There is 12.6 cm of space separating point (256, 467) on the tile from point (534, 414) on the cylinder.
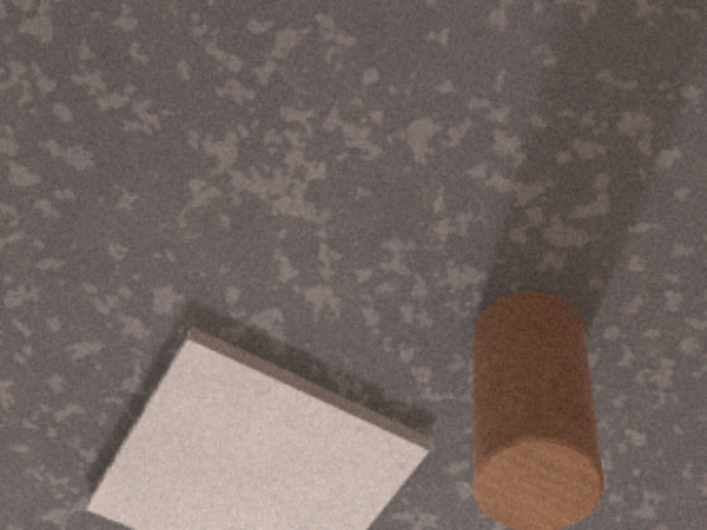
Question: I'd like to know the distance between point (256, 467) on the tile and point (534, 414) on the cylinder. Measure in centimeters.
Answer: 12.6 cm

